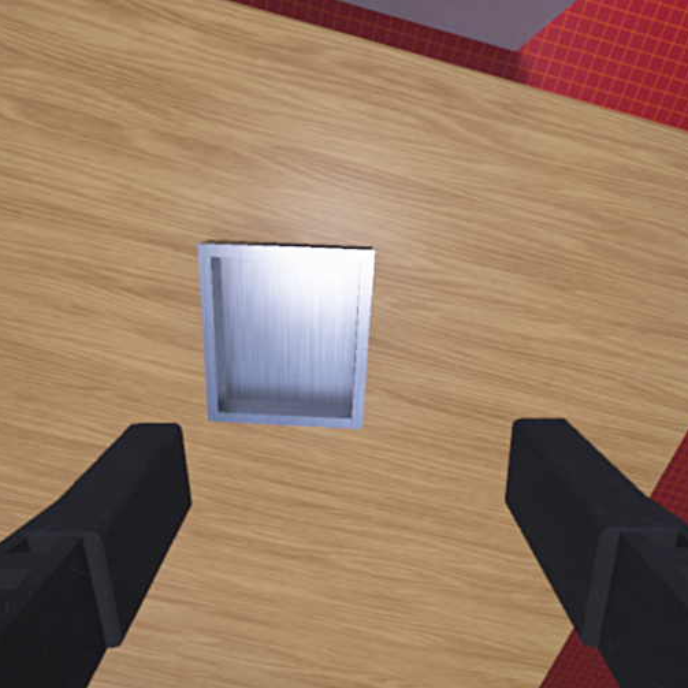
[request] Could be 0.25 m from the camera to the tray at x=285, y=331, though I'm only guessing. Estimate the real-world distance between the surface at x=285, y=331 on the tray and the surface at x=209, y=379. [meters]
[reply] 0.062 metres.
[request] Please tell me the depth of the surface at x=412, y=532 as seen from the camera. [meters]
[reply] 0.378 metres.
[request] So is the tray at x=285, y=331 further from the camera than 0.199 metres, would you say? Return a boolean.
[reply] True
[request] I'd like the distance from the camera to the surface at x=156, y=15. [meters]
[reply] 0.258 metres.
